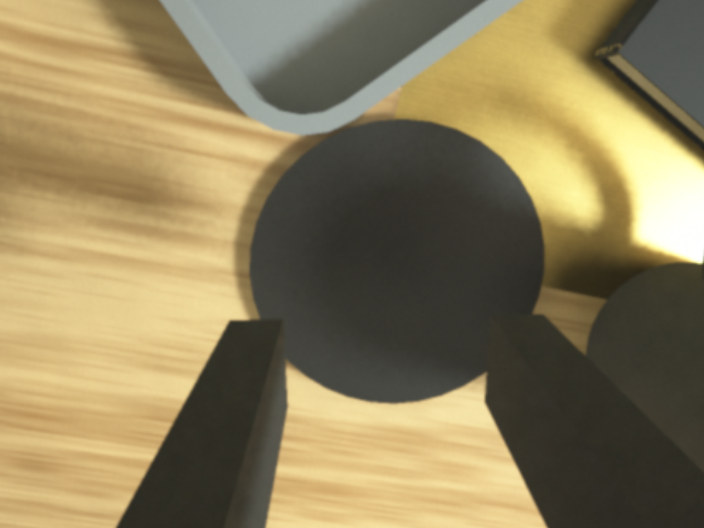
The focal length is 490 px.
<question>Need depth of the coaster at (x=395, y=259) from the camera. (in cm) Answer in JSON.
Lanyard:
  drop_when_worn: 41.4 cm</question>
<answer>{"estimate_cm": 17.4}</answer>
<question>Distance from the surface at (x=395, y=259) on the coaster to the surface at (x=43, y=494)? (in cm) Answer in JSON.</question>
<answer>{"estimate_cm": 17}</answer>
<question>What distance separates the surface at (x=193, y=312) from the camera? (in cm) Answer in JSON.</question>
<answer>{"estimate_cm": 18.1}</answer>
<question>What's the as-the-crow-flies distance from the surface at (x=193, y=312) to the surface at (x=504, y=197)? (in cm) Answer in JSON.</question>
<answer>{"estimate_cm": 11.8}</answer>
